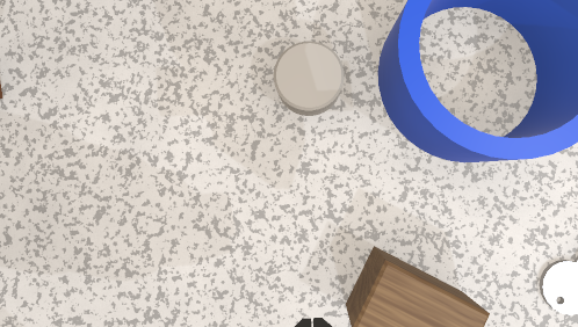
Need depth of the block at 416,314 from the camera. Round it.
Approx. 16 cm.

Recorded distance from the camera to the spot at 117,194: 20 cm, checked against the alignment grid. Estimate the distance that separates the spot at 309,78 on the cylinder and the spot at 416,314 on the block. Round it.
Approx. 11 cm.

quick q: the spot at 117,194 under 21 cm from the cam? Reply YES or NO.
YES.

